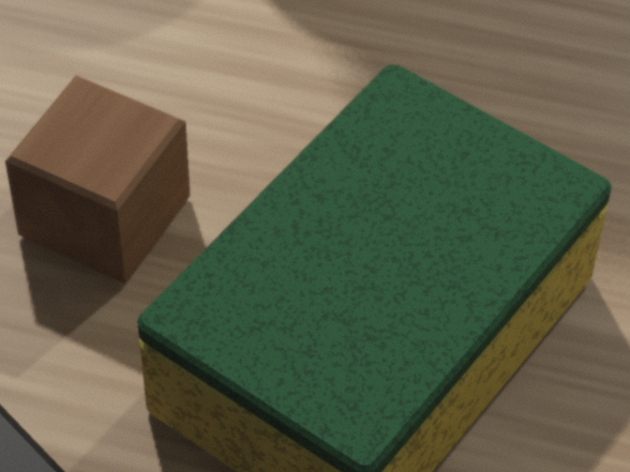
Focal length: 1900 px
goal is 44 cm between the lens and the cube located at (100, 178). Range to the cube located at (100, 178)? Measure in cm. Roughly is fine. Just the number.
39
